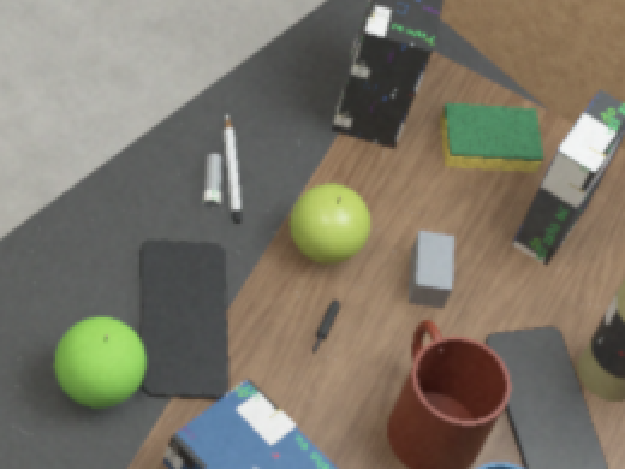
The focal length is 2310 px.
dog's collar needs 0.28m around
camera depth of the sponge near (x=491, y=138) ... 2.16m
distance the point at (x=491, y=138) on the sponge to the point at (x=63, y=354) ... 0.49m
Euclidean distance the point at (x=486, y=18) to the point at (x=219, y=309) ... 0.66m
